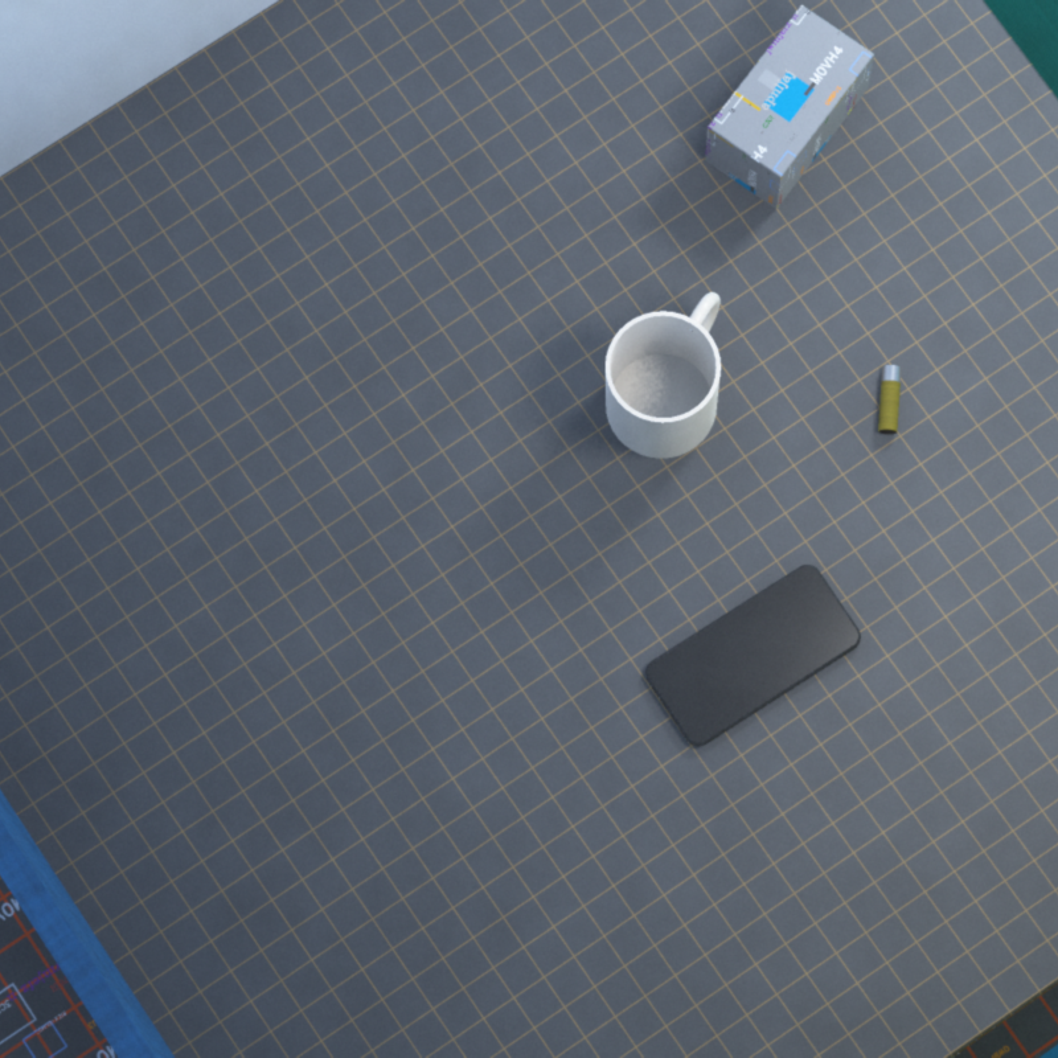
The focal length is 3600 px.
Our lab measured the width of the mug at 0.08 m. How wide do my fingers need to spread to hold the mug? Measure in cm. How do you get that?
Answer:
Real span = 8.0 cm (from the question)
So the width is 8.0 cm.
